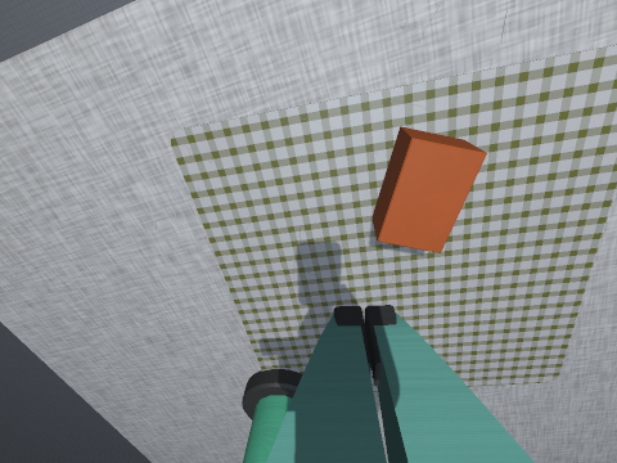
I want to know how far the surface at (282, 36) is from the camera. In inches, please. 7.4
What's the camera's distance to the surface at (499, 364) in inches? 12.2
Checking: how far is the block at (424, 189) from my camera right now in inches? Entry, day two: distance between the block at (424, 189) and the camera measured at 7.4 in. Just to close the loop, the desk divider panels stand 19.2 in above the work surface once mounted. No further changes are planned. 7.4
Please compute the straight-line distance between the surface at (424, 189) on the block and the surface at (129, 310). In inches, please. 12.2
